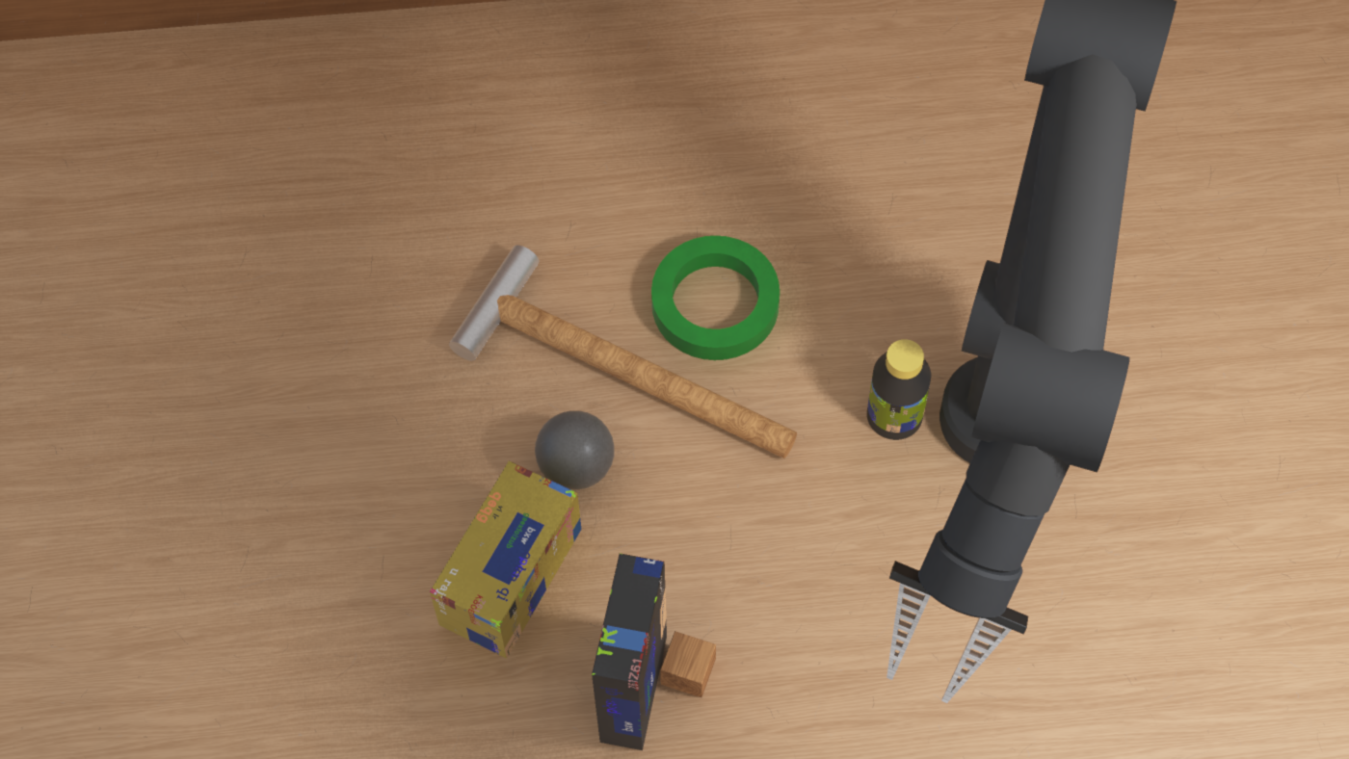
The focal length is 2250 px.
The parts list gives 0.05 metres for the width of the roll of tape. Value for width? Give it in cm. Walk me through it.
True size ≈ 5.0 cm (from the question)
Answer: 5.0 cm
